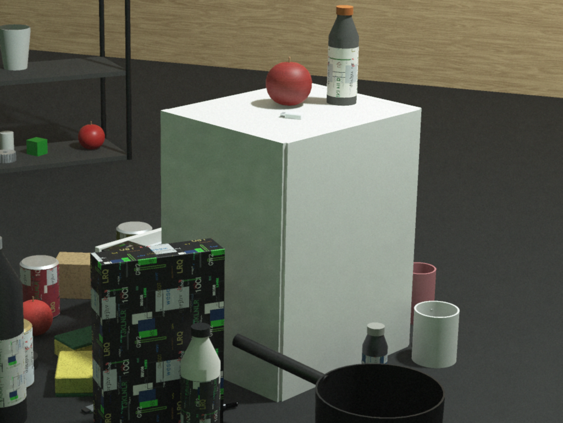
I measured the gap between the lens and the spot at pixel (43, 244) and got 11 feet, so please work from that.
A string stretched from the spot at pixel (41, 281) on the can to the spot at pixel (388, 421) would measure 3 feet.
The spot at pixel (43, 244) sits 11 feet from the camera.
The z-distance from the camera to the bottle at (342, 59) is 9 feet.
